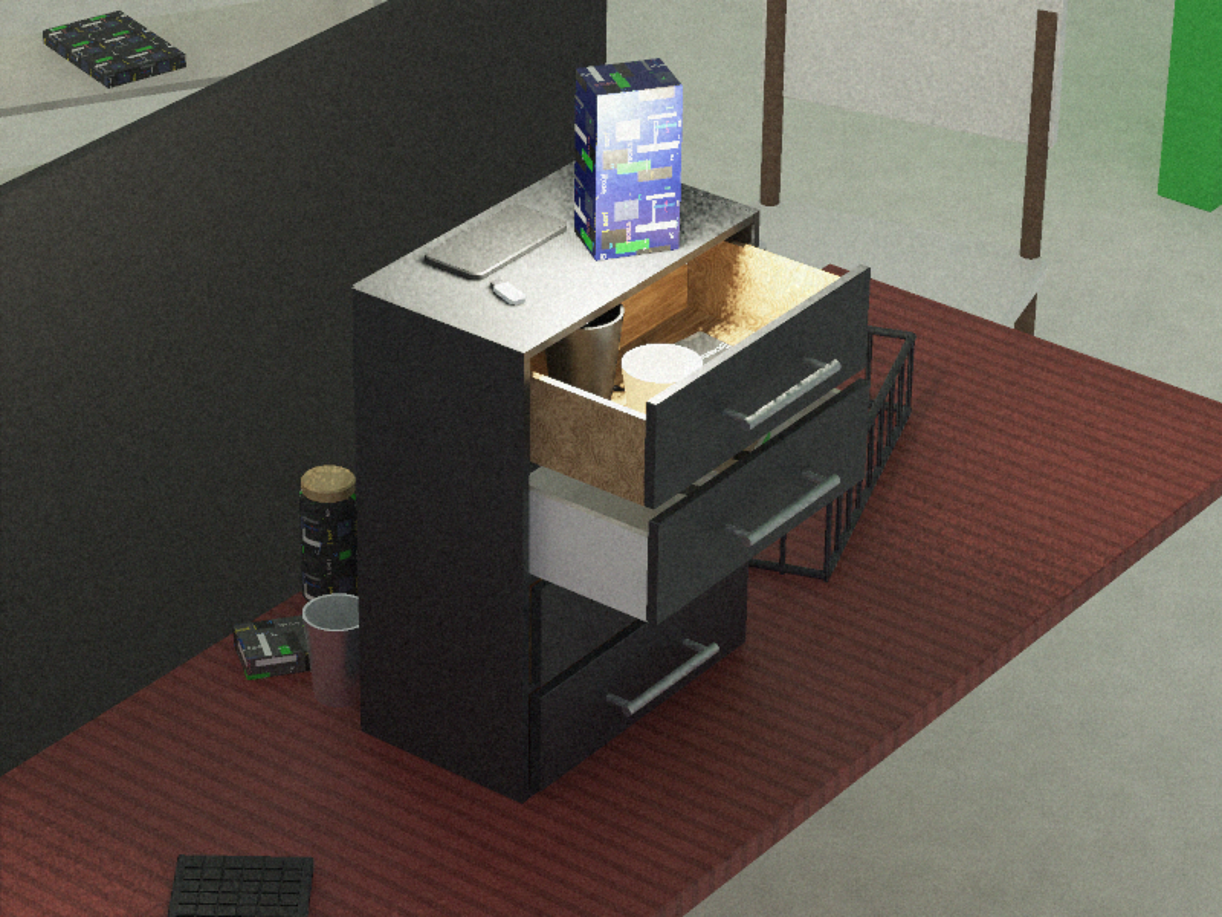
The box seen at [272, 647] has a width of 0.07 m.
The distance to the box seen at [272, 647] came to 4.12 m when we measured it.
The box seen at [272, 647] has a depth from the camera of 4.12 m.
